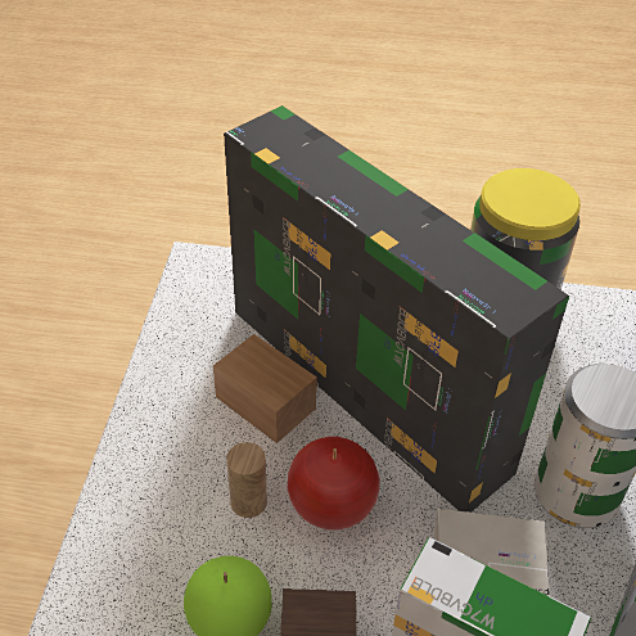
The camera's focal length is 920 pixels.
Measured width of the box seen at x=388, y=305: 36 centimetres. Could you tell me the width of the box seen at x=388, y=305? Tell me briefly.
Based on your figure, 36 centimetres.

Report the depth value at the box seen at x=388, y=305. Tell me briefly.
It's 79.6 centimetres away.

